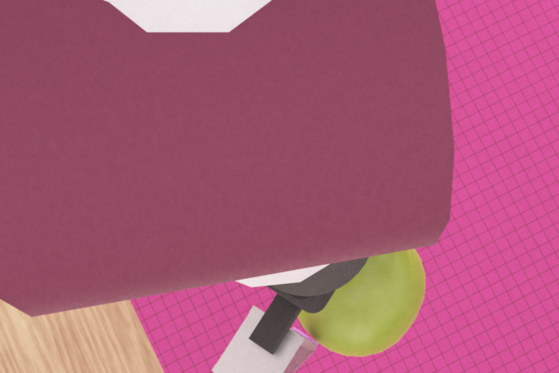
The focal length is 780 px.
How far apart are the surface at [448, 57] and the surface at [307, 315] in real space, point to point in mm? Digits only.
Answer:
371
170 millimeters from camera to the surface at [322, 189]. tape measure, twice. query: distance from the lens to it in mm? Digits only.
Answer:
170
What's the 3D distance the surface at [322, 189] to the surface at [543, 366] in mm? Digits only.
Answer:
578
